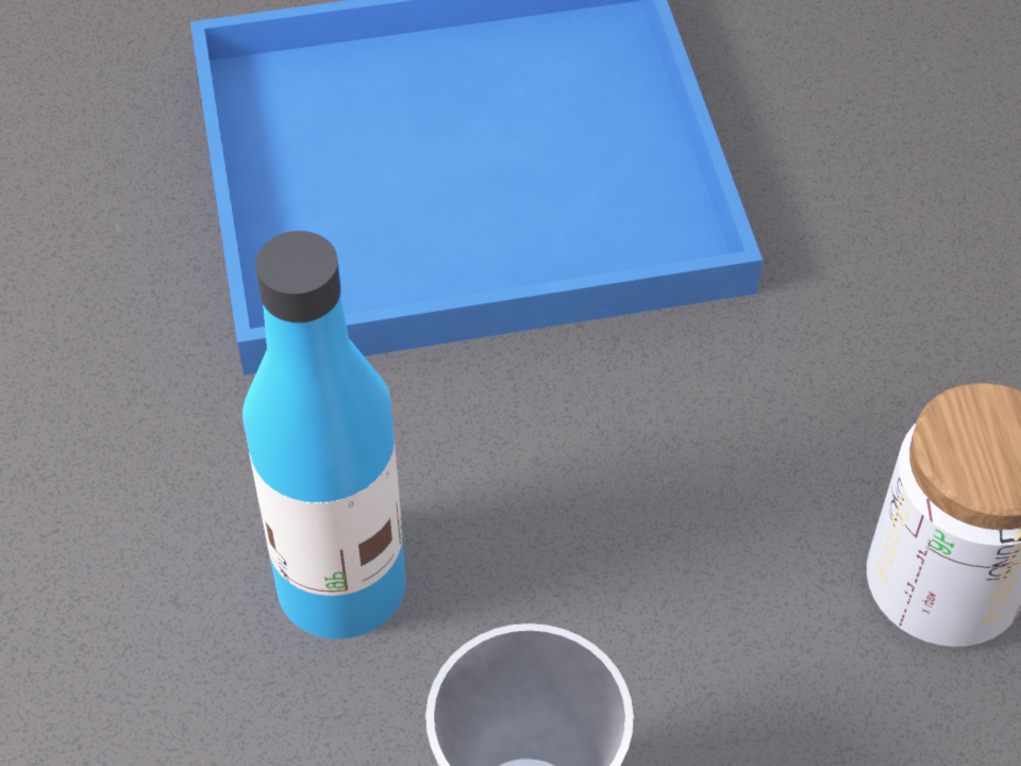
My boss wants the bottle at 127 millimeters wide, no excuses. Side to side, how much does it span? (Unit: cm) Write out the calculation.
Distance ≈ 74.4 cm
Endpoints: (247, 441), (392, 428)
Apparent size = √((392 − 247)² + (441 − 428)²) = 146 px
Focal length ≈ 1860 px
Actual size = distance × apparent size / focal length = 74.4 × 146 / 1860 = 5.8 cm
